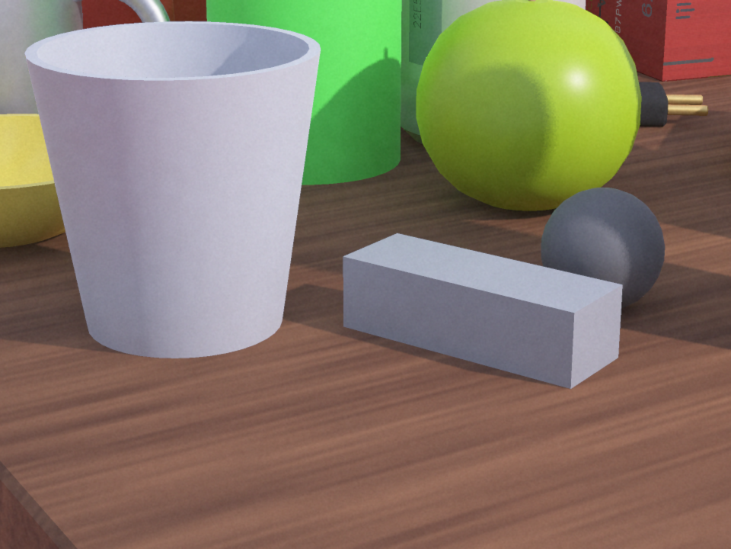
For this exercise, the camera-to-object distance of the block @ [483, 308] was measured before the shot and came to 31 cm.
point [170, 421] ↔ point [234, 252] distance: 3.9 cm
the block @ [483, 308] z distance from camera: 31 cm
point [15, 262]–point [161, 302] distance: 7.4 cm
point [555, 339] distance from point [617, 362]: 2 cm
